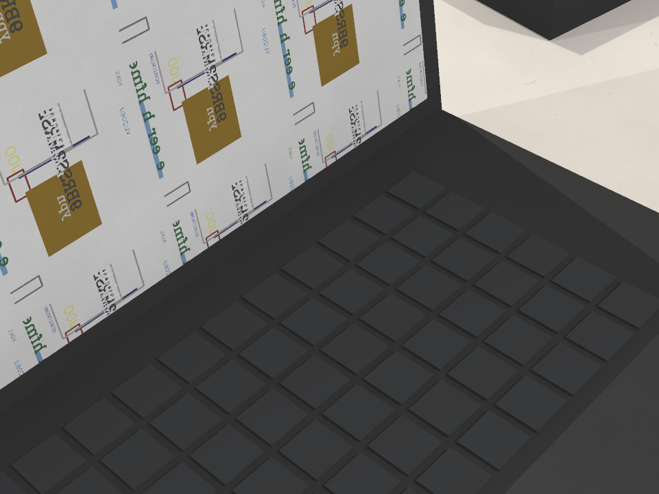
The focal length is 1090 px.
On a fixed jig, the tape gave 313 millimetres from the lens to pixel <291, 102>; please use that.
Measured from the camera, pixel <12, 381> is 276 millimetres away.
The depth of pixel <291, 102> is 313 millimetres.
